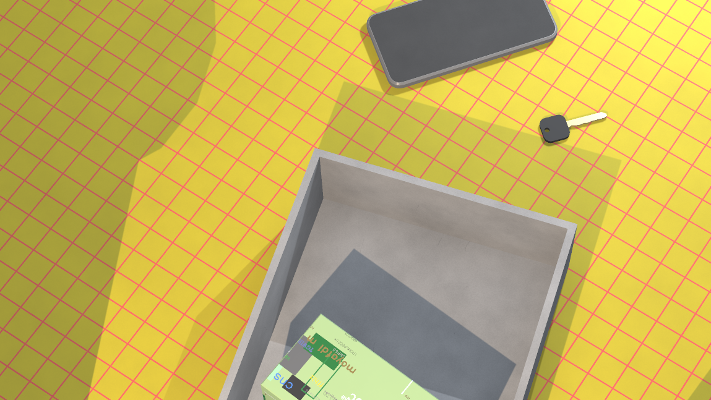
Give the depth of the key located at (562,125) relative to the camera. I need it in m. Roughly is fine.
1.4 m
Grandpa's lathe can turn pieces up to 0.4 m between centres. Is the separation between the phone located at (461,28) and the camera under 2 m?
yep
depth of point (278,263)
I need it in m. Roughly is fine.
1.3 m
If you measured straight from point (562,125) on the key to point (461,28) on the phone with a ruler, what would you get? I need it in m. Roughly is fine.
0.1 m
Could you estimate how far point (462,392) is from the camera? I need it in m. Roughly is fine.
1.4 m
